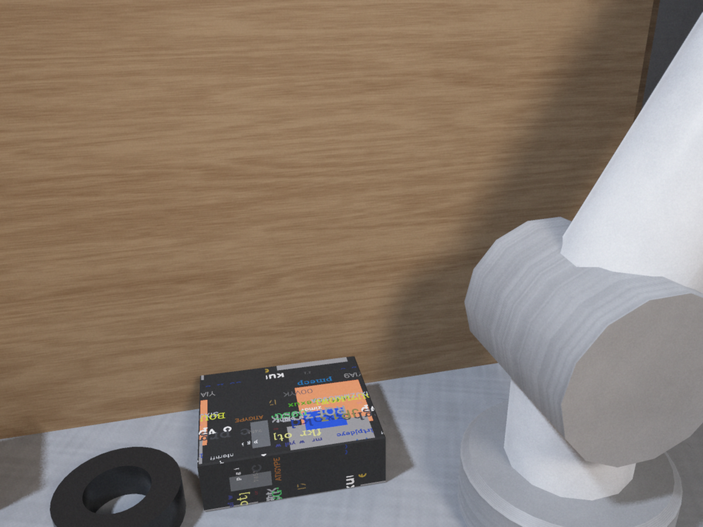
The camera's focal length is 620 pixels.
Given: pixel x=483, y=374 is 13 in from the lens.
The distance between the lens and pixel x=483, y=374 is 13 in.
